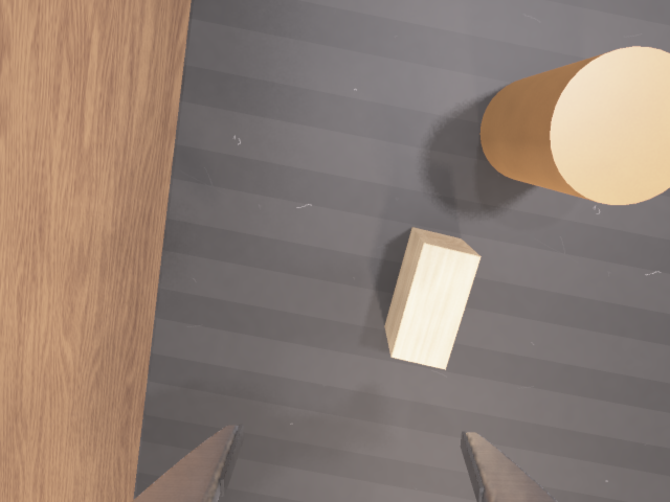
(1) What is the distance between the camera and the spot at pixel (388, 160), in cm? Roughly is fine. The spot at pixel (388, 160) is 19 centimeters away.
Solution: 19 centimeters
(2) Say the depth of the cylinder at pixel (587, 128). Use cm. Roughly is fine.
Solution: About 12 centimeters
